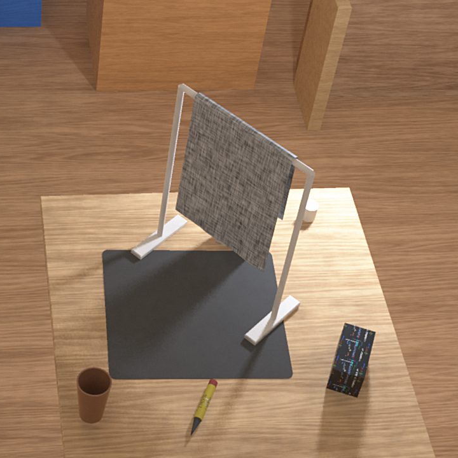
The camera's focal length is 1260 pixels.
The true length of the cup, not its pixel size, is 0.12 m.
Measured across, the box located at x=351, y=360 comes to 0.07 m.
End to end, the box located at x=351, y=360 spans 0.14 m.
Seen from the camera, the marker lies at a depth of 2.48 m.
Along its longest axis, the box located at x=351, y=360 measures 0.14 m.
